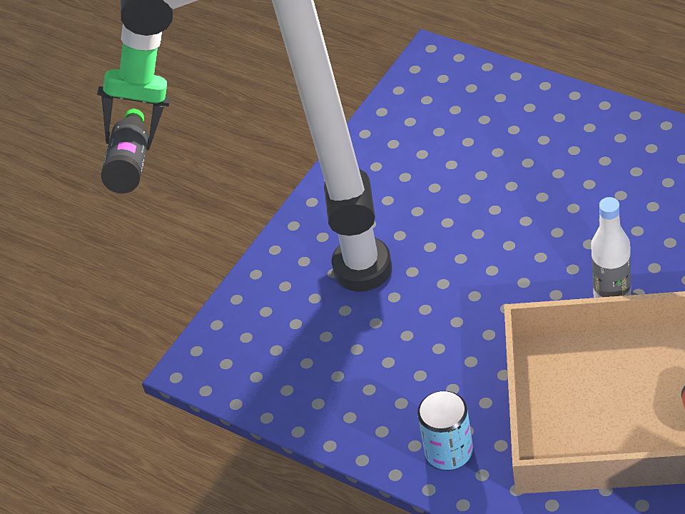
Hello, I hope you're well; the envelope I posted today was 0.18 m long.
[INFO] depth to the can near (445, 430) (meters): 2.64
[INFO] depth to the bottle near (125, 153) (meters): 2.65
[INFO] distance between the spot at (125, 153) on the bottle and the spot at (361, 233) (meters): 0.44
